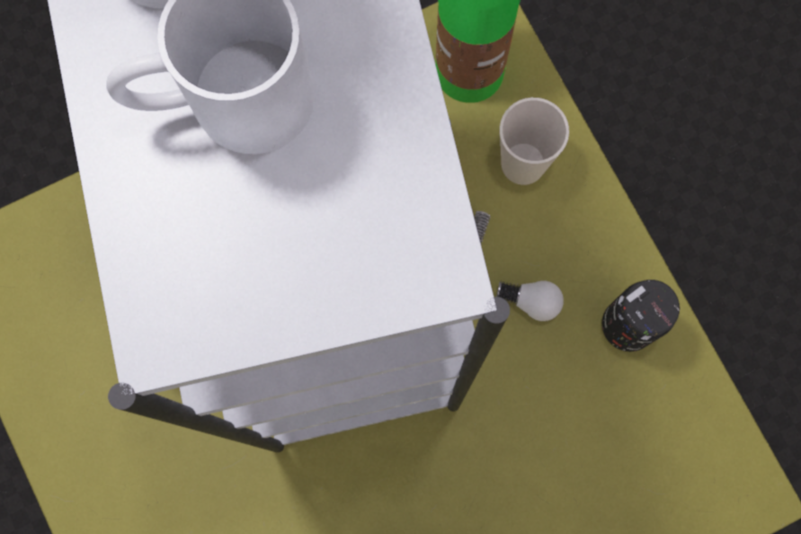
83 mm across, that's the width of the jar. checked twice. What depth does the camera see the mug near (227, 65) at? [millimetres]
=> ~697 mm
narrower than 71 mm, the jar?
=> No
